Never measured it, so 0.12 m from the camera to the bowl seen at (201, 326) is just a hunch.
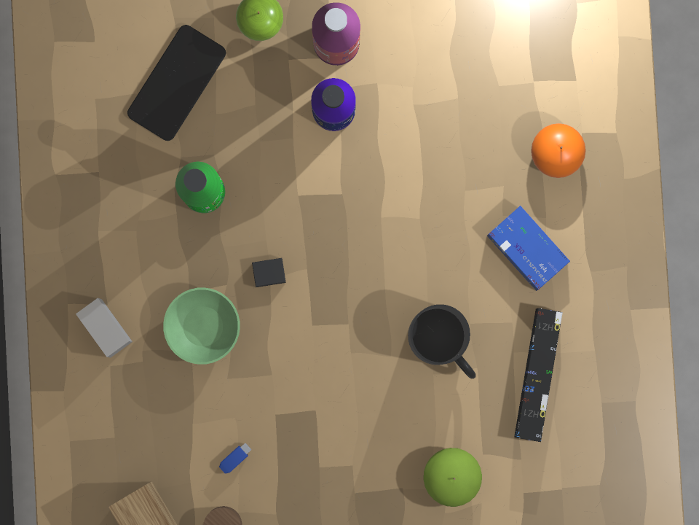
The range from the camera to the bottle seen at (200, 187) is 2.73 m.
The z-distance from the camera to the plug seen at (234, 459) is 2.86 m.
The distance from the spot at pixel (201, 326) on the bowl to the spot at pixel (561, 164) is 0.56 m.
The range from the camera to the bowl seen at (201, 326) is 2.89 m.
